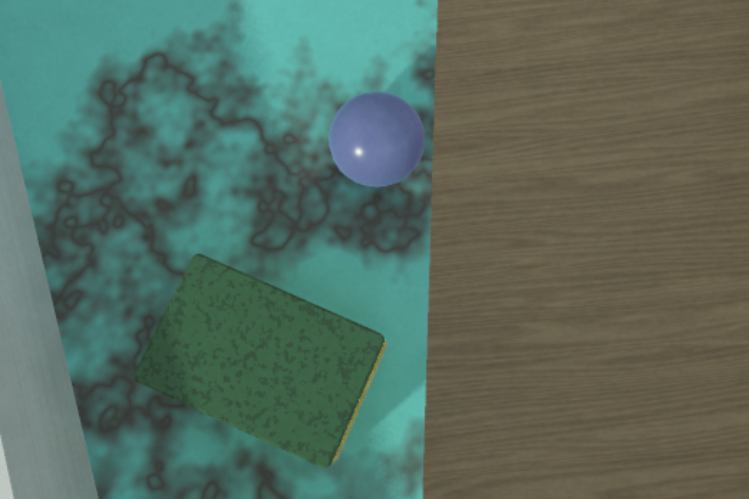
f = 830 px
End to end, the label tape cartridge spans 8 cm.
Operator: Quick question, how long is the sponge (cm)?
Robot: 8.7
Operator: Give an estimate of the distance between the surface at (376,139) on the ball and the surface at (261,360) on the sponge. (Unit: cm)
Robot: 10.2
